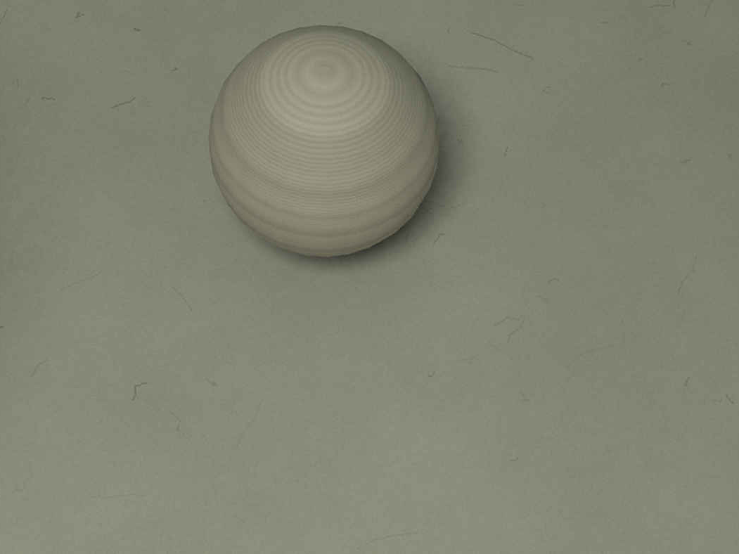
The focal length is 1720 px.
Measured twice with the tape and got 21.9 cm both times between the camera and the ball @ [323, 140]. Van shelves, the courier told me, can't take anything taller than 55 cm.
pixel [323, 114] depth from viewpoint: 21.9 cm
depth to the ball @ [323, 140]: 21.9 cm
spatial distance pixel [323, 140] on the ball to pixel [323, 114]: 0.3 cm
